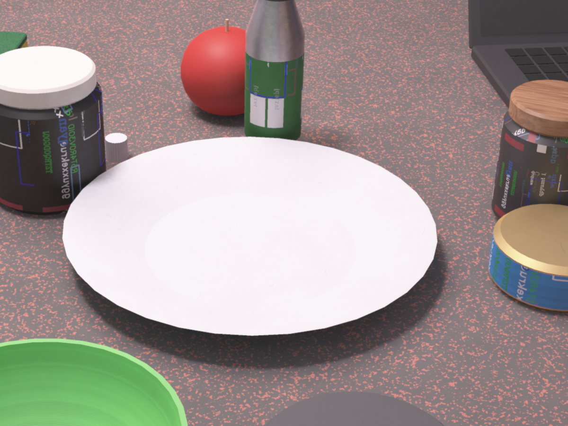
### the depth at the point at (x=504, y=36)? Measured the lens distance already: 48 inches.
48 inches

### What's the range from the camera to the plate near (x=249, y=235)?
35.6 inches

